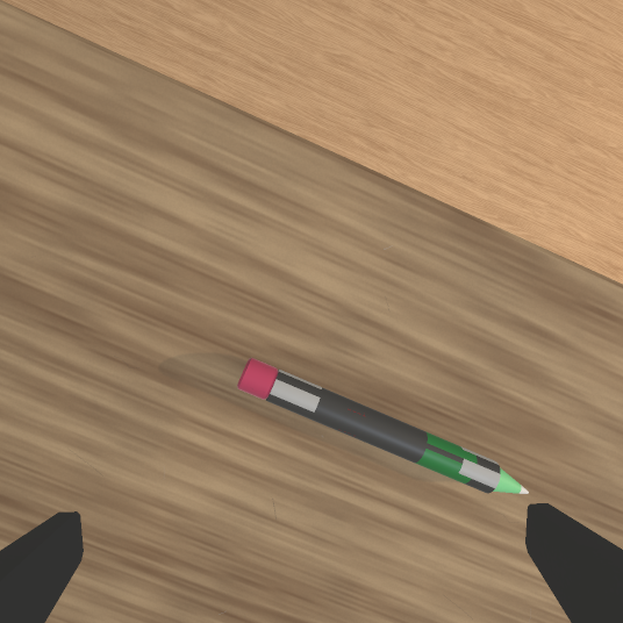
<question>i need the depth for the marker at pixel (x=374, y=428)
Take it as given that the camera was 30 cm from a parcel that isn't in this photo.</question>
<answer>16.8 cm</answer>
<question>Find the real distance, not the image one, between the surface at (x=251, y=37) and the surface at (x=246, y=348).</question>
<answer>110.1 cm</answer>
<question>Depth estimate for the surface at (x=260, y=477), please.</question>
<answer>18.4 cm</answer>
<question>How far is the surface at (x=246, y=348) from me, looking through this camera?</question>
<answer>17.6 cm</answer>
